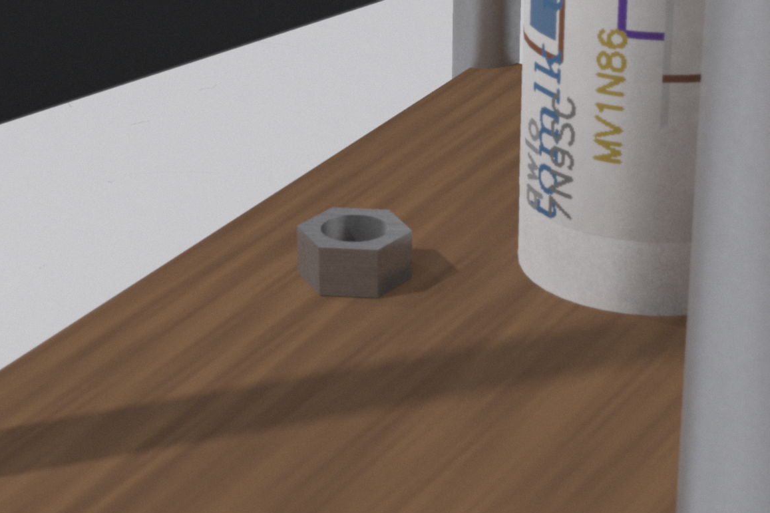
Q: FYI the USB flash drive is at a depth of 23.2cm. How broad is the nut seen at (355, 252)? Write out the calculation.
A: Distance: about 46.5 cm
Edges: (298, 252), (411, 253)
Span in pixels = sqrt((411 - 298)^2 + (253 - 252)^2) = 113 px
Focal length: about 2430 px
Actual span = distance * span in pixels / focal length = 46.5 * 113 / 2430 = 2.2 cm
